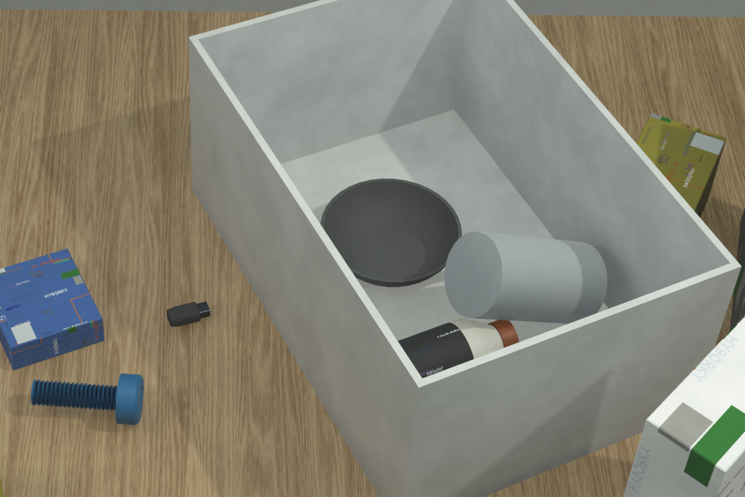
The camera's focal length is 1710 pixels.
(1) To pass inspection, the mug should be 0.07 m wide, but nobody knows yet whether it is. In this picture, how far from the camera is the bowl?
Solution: Approximately 1.43 m.
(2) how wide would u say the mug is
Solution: Approximately 0.06 m.
